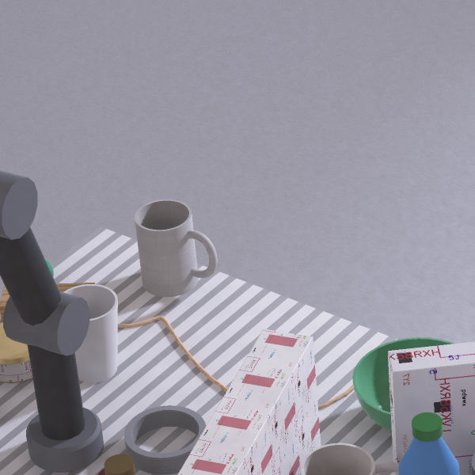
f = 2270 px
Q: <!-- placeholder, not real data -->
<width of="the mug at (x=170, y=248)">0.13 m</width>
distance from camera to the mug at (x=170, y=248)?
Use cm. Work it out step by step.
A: Real size ≈ 9.2 cm
Endpoints: (138, 251), (211, 242)
Size in pixels = sqrt((211 - 138)^2 + (251 - 242)^2) = 74 px
Depth = focal length * real size / size in pixels = 2270 * 9.2 / 74 = 282.2 cm
